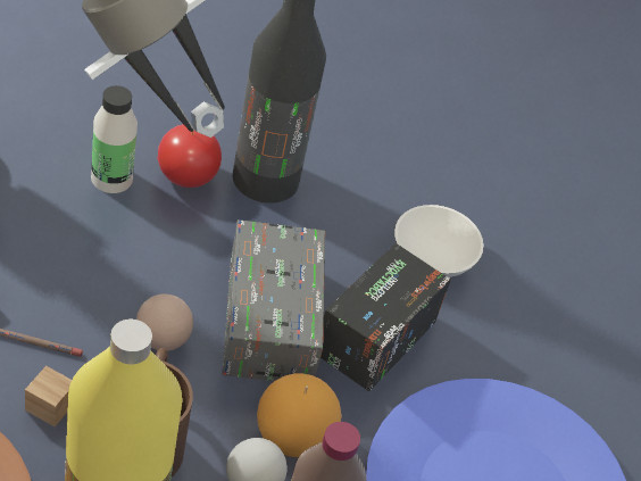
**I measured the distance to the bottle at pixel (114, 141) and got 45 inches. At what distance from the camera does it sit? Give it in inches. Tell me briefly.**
The distance between the lens and the bottle at pixel (114, 141) is 45 inches.

